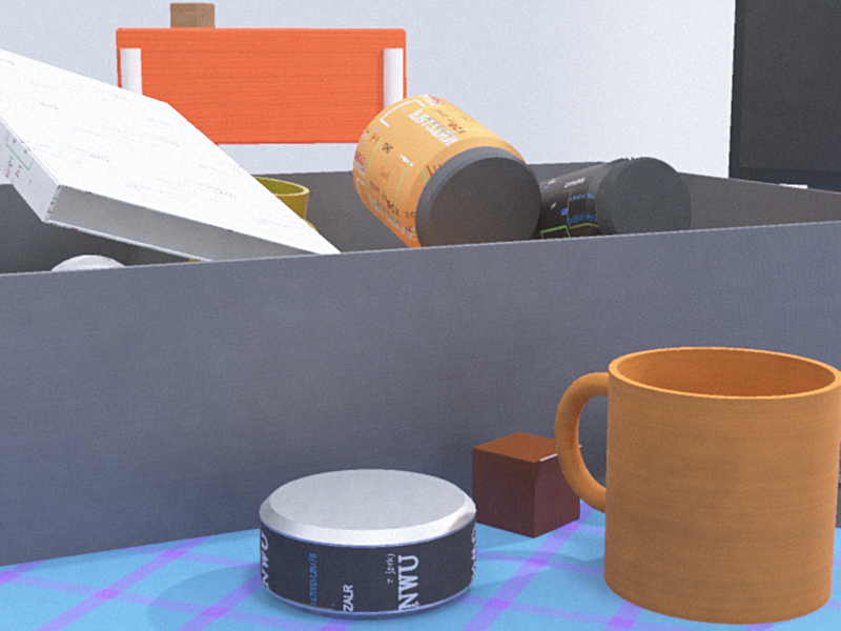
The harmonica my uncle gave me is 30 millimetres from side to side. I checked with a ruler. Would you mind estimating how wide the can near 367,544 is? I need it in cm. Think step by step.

Distance from the camera ≈ 54.4 cm
Opposite edges: (260, 544), (474, 544)
Apparent size = 474 − 260 = 214 px
Focal length ≈ 1420 px
True size = distance from the camera × apparent size ÷ focal length = 54.4 × 214 ÷ 1420 = 8.2 cm
